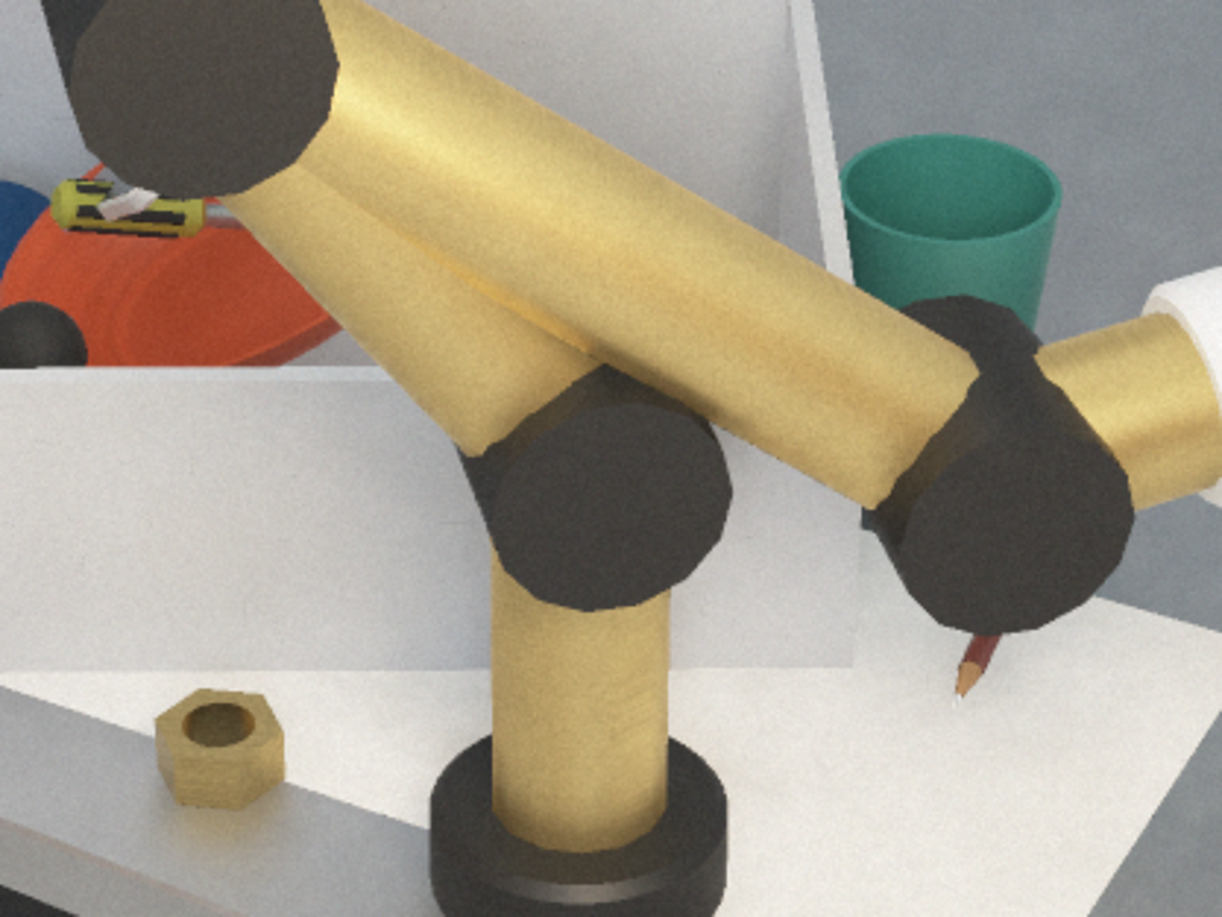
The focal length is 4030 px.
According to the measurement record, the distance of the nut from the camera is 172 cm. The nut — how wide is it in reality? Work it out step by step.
Depth ≈ 172.0 cm (your figure)
Edges: (156, 750), (282, 750)
Apparent span = 282 - 156 = 126 px
Actual span = depth · apparent span / focal length = 172.0 · 126 / 4030 = 5.4 cm
